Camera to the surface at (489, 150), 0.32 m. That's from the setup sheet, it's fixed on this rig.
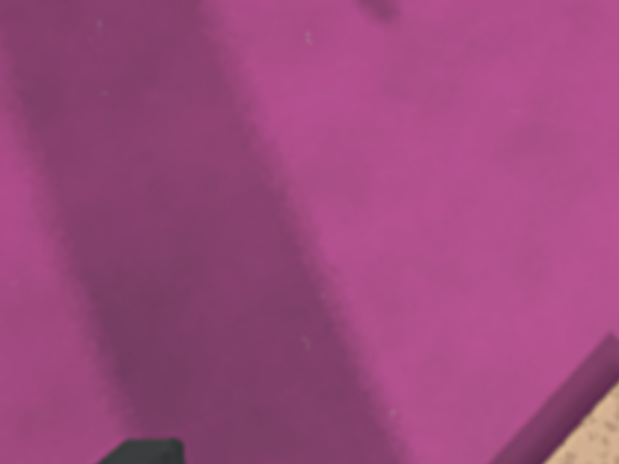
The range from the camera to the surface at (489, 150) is 0.32 m.
